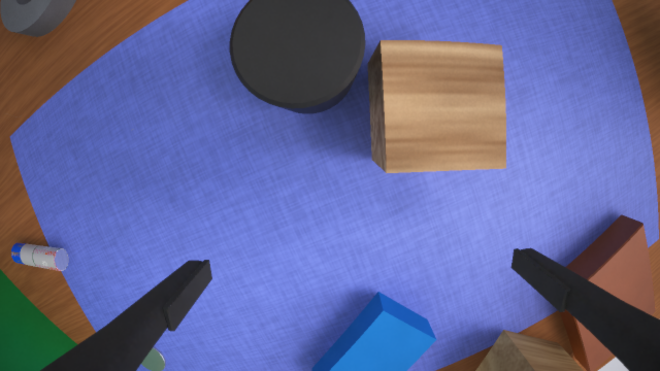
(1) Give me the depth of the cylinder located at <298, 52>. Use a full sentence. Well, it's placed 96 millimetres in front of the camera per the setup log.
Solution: The cylinder located at <298, 52> has a depth from the camera of 96 millimetres.
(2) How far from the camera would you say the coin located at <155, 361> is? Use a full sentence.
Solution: The distance between the lens and the coin located at <155, 361> is 175 millimetres.
